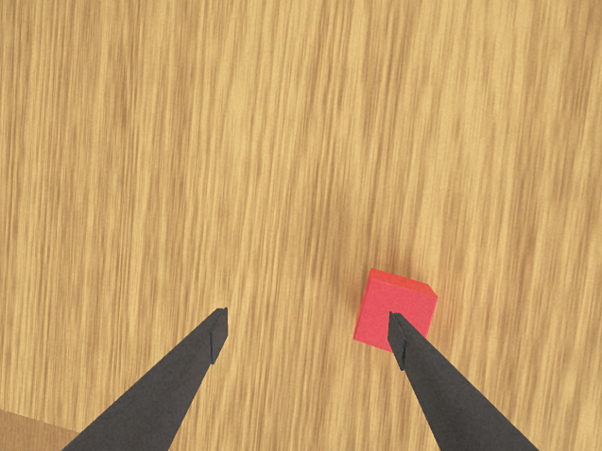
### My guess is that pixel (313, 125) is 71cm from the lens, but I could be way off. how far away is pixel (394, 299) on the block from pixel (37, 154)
~33.6cm

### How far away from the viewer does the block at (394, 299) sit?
~19.3cm

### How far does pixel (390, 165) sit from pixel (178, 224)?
~17.5cm

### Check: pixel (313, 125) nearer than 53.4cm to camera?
yes

